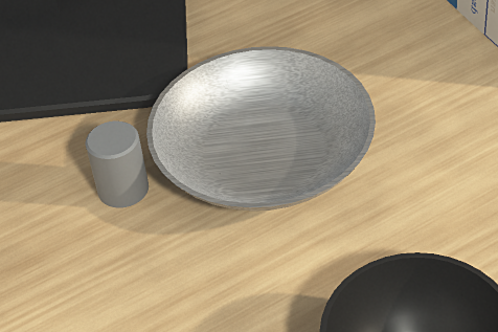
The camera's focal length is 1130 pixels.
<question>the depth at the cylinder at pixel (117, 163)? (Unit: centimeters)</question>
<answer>60.4 cm</answer>
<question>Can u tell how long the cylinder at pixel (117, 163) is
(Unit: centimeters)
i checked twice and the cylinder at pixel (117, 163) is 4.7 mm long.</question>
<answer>About 4.7 cm, going by the photo. Is 4.7 mm a typo?</answer>
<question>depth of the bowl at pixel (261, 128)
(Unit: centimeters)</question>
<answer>66.4 cm</answer>
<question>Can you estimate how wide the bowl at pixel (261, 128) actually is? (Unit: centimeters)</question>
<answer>12.7 cm</answer>
